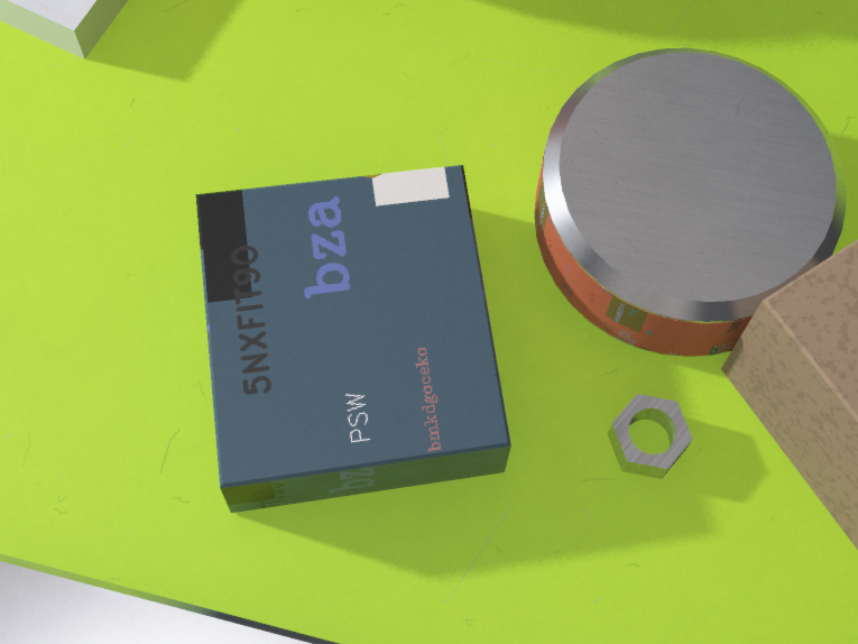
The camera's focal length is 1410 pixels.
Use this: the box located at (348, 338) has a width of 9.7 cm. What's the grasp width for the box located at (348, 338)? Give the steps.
Actual span: about 9.7 cm (from the question)
Answer: 9.7 cm
